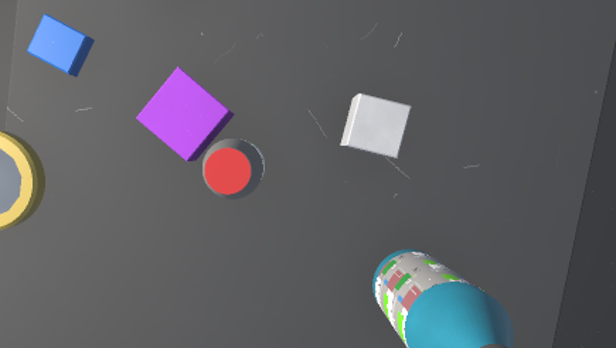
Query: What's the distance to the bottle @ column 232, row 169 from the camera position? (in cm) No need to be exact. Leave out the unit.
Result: 36
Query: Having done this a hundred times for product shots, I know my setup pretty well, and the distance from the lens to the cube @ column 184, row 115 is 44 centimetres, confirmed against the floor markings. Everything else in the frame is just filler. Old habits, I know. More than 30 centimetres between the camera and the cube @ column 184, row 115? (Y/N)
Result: Y
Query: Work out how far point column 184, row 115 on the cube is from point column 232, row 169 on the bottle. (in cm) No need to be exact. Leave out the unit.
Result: 11
